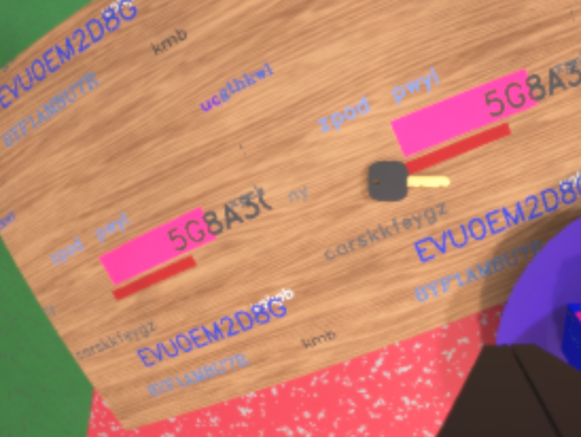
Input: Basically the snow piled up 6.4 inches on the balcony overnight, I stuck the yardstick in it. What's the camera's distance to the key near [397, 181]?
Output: 13.2 inches
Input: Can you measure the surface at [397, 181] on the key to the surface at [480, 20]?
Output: 4.7 inches
